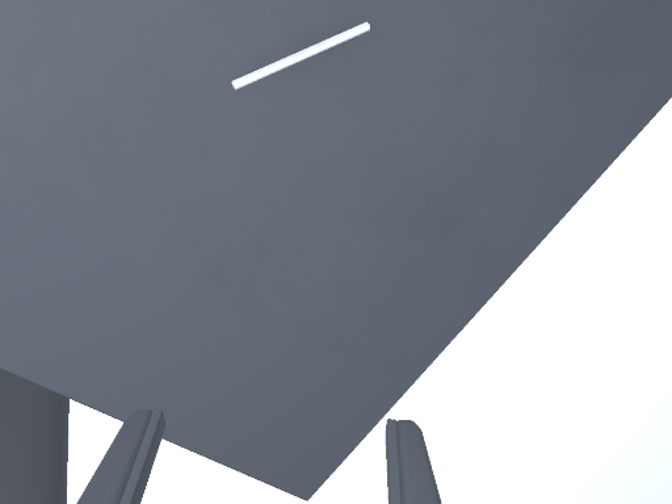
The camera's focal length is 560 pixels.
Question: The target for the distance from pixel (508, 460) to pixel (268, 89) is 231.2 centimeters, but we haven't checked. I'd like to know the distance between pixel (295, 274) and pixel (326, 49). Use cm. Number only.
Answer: 13

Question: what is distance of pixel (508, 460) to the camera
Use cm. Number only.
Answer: 172.8

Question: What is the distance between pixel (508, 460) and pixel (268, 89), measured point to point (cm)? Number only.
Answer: 171.5

